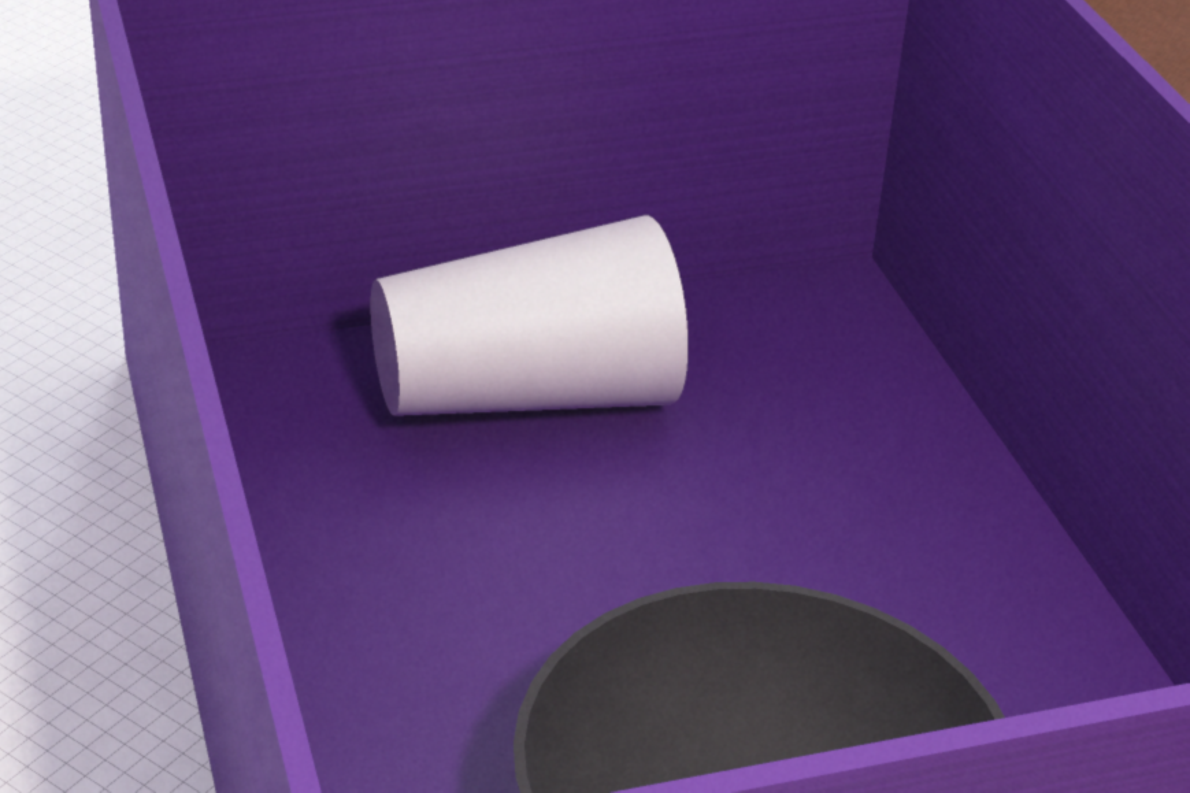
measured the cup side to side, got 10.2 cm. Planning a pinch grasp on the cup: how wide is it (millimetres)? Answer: 102
